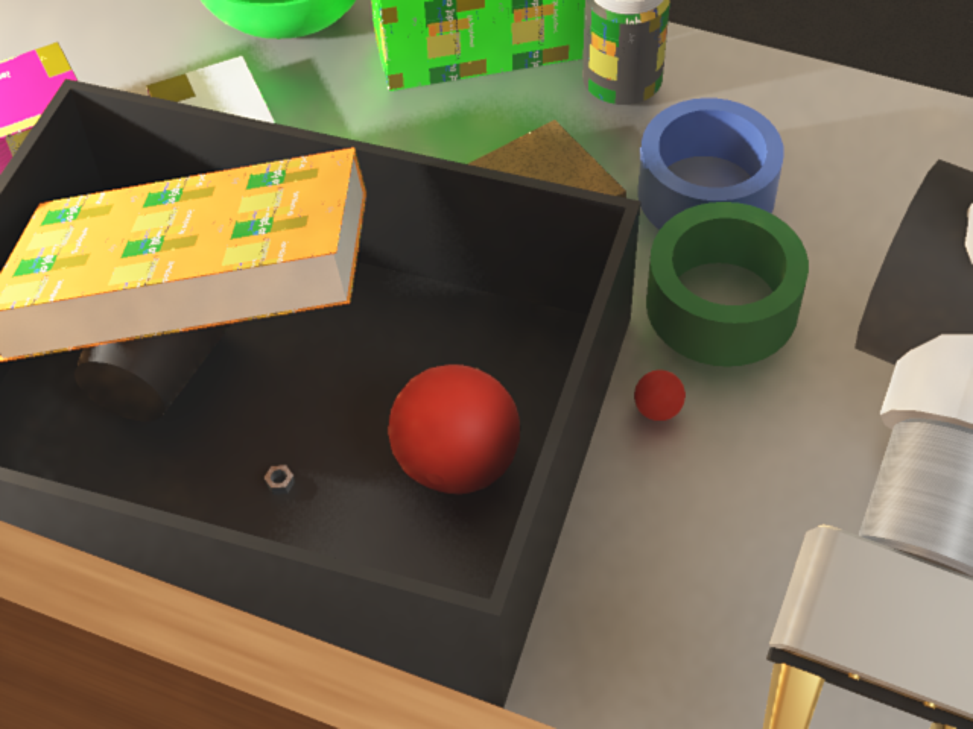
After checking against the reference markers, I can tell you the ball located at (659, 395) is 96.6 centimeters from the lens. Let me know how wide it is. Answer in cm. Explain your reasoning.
Depth ≈ 96.6 cm (as stated)
Edge pixels: (634, 395), (684, 395)
Size in pixels = 684 - 634 = 50 px
Focal length ≈ 1540 px
Real size = depth · size in pixels / focal length = 96.6 · 50 / 1540 = 3.1 cm
